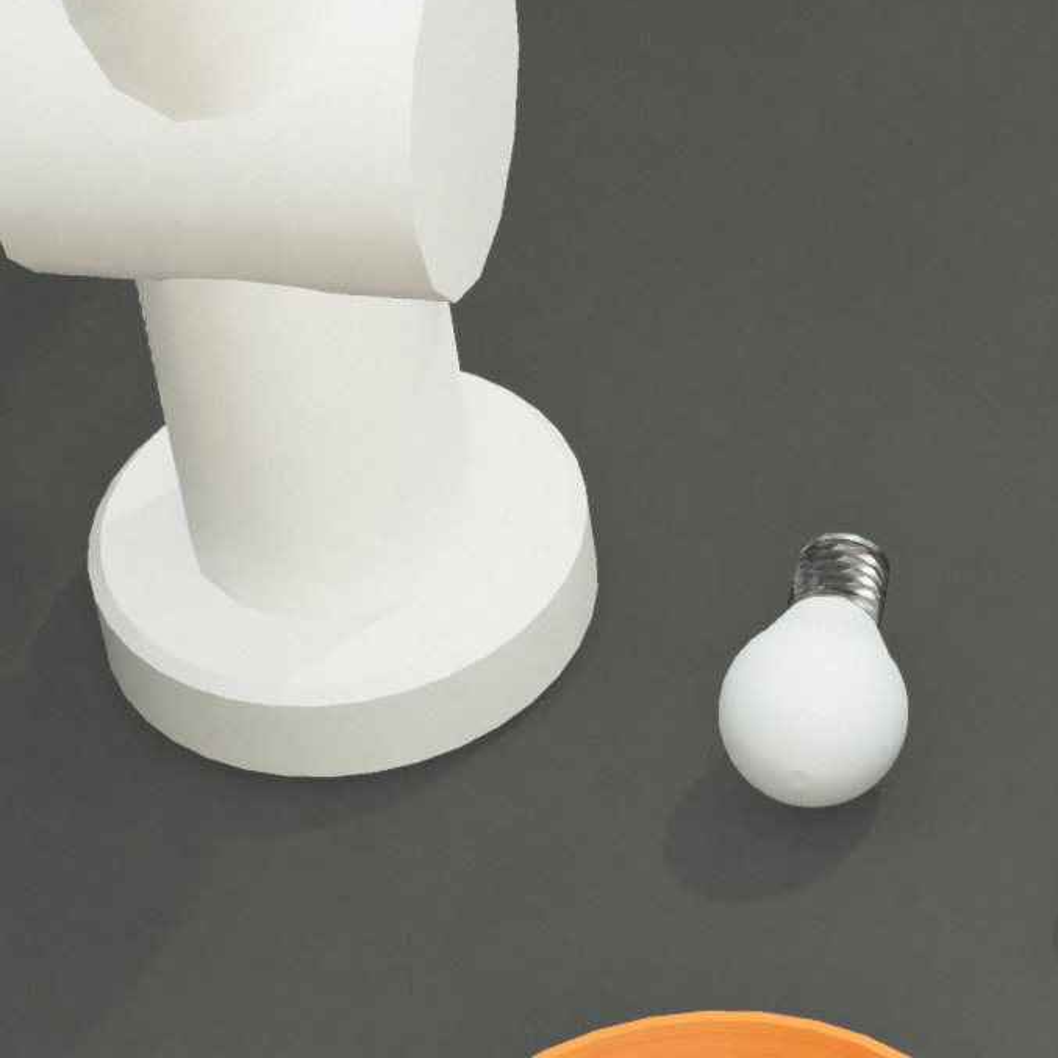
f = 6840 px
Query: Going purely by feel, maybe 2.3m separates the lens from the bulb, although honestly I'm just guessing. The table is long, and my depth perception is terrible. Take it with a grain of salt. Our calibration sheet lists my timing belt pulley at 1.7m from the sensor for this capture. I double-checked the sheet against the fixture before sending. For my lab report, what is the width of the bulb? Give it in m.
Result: 0.04m
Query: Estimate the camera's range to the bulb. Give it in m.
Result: 1.79m
